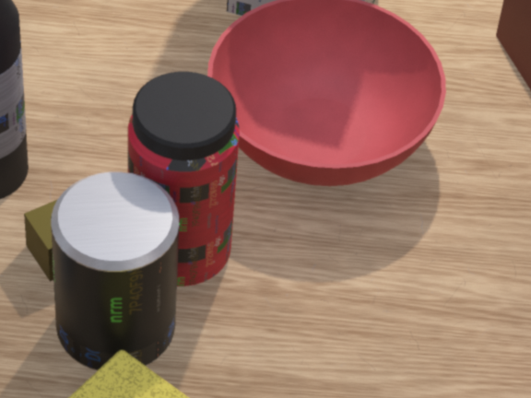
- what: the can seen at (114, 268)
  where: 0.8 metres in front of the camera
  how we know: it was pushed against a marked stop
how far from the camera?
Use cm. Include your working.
Distance from the camera ≈ 80.0 cm, as given
There's nothing to calculate: the depth is 80.0 cm.
